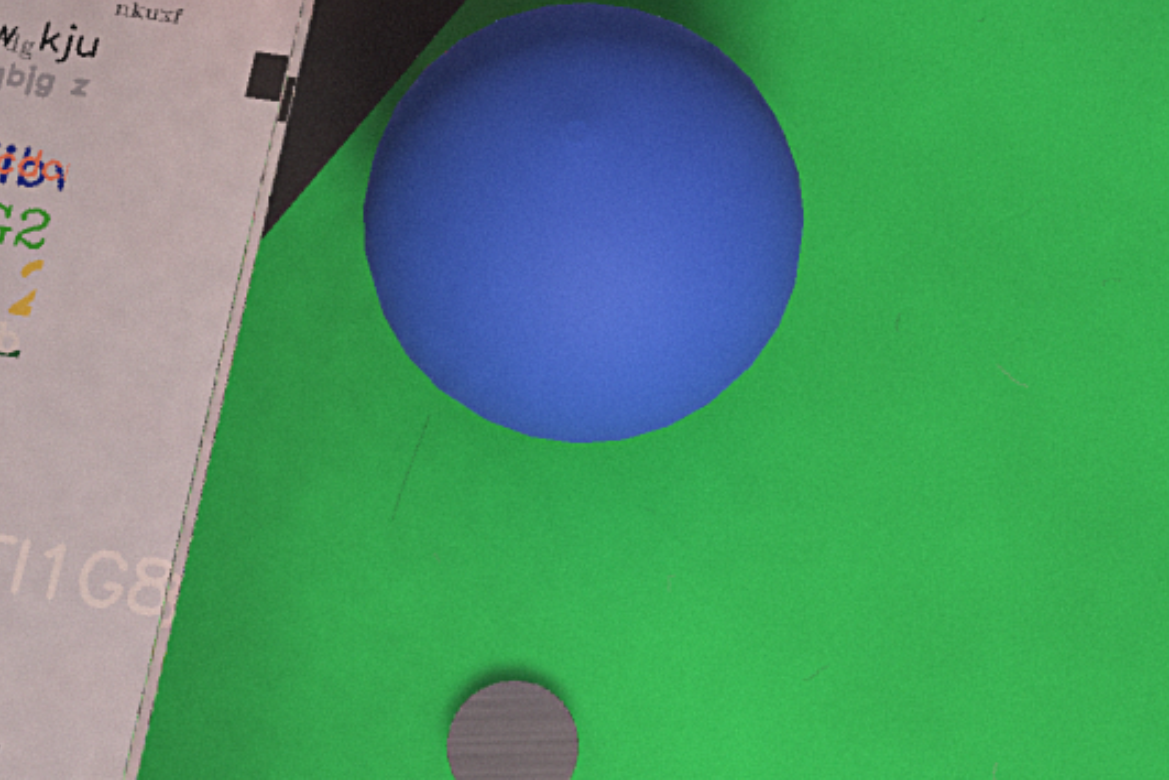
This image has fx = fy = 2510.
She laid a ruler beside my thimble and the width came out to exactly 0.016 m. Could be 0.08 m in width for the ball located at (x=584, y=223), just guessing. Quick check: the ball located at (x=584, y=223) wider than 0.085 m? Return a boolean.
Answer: False
